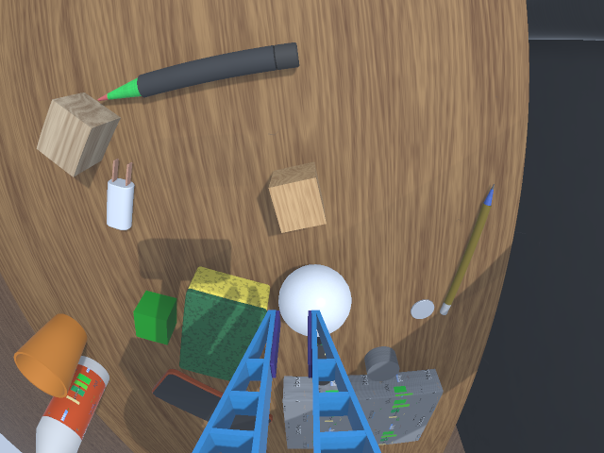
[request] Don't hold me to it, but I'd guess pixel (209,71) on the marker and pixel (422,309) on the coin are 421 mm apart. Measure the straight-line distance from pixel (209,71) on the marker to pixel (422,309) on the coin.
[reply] About 268 mm, straight-line.
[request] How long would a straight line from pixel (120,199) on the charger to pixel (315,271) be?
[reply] My estimate is 160 mm.
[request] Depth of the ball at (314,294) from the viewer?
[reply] 230 mm, roughly.
